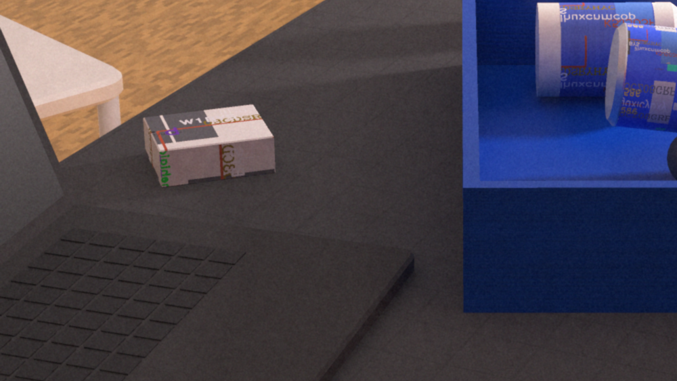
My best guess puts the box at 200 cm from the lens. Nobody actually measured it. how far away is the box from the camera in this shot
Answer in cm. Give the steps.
Physical size ≈ 8.5 cm
Endpoints: (146, 153), (272, 137)
Apparent size = √((272 - 146)² + (153 - 137)²) = 127 px
Focal length ≈ 1880 px
Distance from the camera = focal length · physical size / apparent size = 1880 · 8.5 / 127 = 125.8 cm
